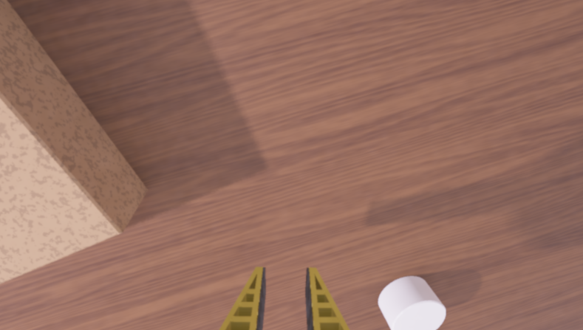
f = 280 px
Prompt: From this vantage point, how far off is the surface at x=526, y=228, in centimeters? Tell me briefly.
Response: Its depth is about 19.5 centimeters.

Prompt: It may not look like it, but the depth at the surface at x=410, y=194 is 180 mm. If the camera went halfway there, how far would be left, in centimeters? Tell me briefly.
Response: Going by the figure you gave, it's 9 centimeters.

